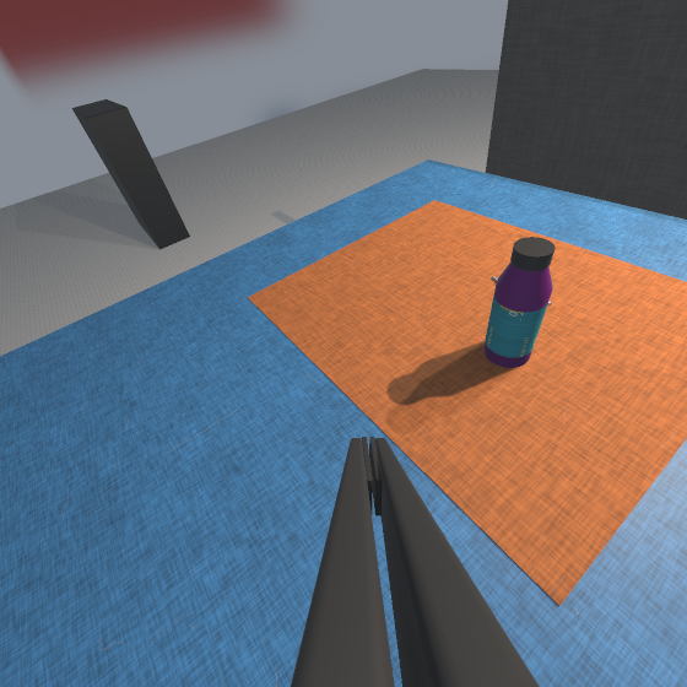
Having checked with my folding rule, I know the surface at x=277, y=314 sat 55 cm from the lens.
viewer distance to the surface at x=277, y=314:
55 cm
